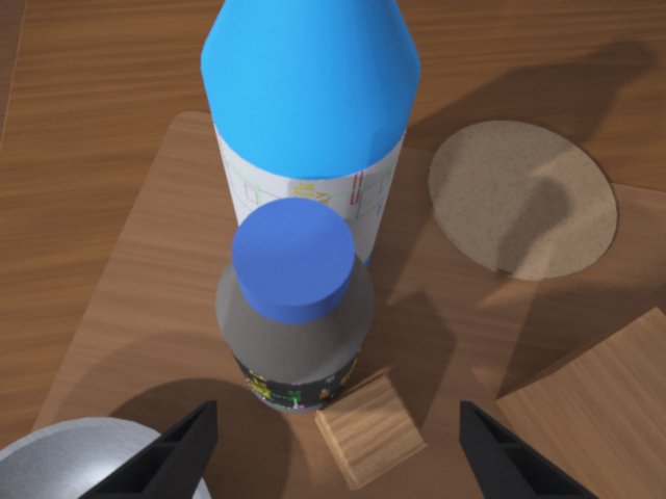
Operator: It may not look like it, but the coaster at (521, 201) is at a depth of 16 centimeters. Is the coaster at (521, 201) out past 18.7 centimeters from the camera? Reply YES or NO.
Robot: NO
